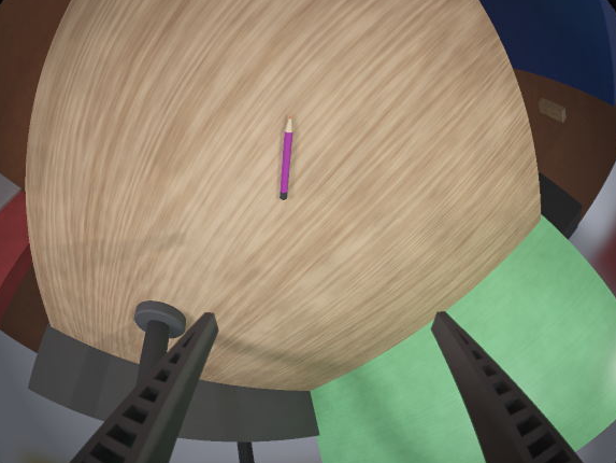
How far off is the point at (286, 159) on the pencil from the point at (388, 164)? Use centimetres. roughly 11.1 cm
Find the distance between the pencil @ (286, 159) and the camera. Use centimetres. The camera is 21.1 cm from the pencil @ (286, 159).
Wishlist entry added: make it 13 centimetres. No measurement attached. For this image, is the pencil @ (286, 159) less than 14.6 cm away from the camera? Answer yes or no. No.
